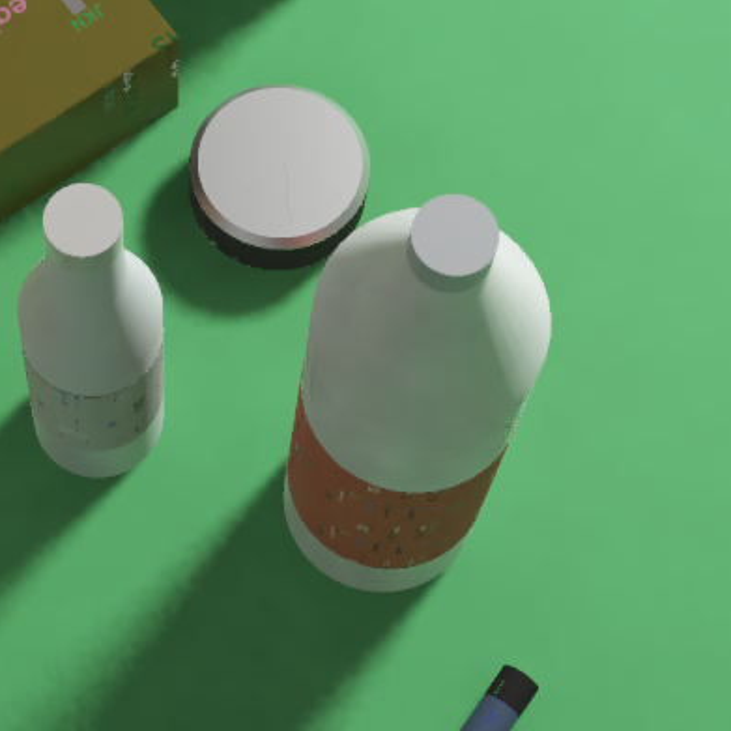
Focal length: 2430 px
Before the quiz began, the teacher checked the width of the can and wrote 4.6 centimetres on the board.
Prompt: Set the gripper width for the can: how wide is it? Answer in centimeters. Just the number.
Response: 4.6

